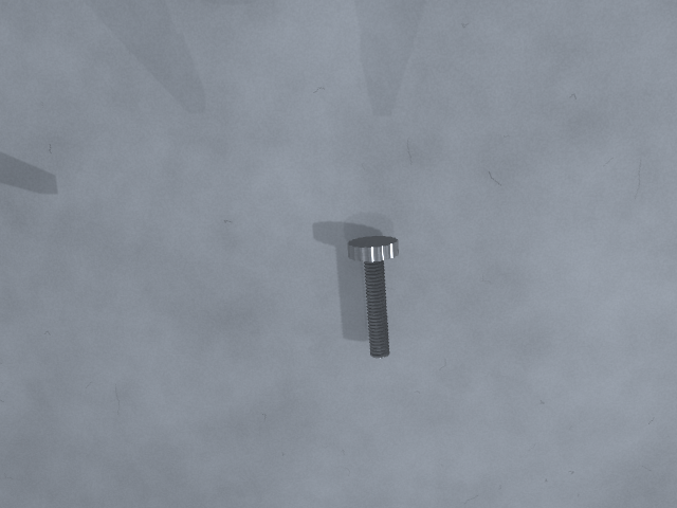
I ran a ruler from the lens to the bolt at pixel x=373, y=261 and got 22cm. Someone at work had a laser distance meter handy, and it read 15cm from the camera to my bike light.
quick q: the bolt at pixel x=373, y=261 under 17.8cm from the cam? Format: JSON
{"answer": false}
